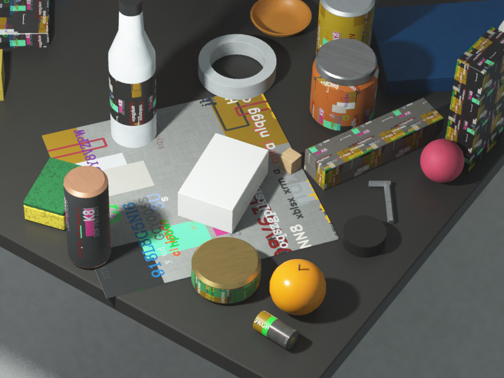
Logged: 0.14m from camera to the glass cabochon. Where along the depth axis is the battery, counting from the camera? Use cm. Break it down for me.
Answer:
True size ≈ 2.5 cm
Opposite edges: (270, 339), (281, 321)
Size in the image = √((281 − 270)² + (339 − 321)²) = 21 px
Focal length ≈ 1830 px
Depth = focal length × true size ÷ size in the image = 1830 × 2.5 ÷ 21 = 217.9 cm
